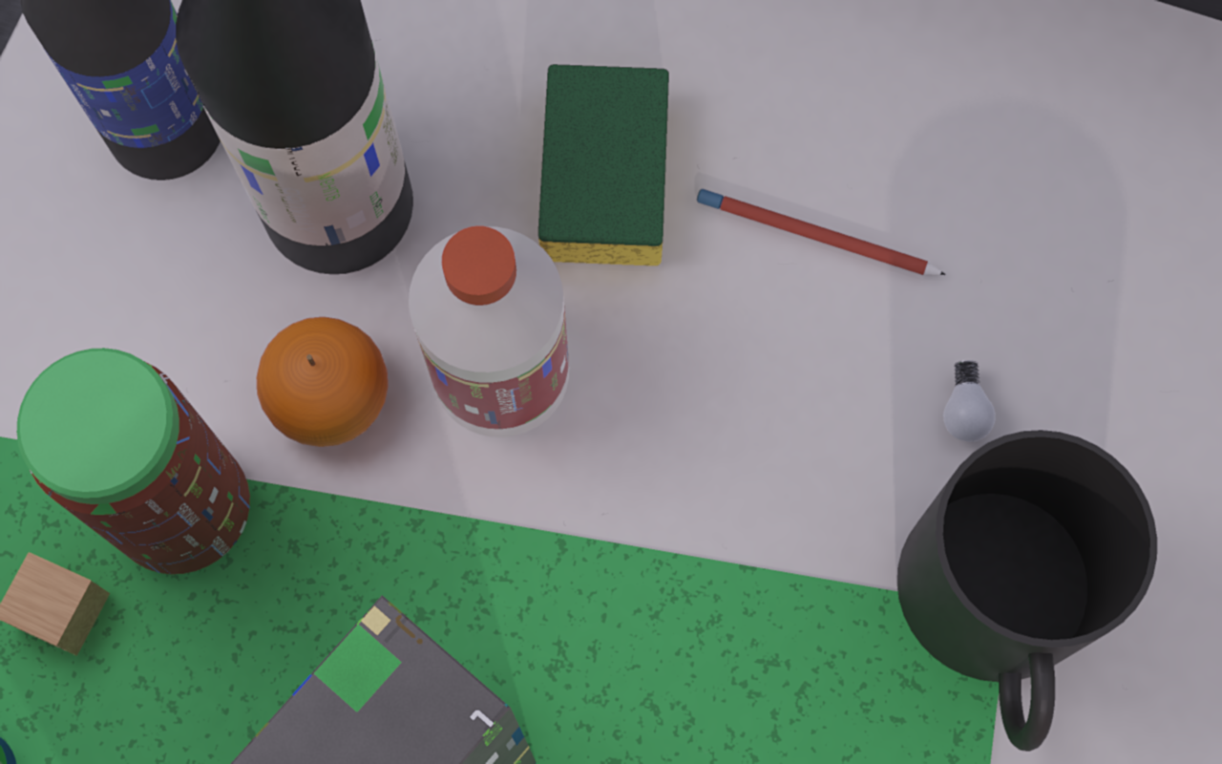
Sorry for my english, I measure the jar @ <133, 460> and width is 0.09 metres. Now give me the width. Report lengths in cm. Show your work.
Actual span = 9.0 cm (as stated)
No estimate is needed, so the answer is 9.0 cm.
